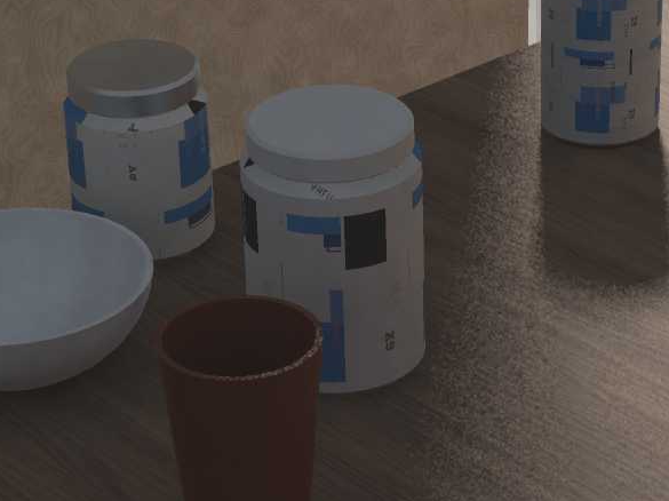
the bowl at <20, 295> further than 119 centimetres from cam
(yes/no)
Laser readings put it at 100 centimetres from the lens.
no
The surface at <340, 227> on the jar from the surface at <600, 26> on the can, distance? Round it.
~22 centimetres
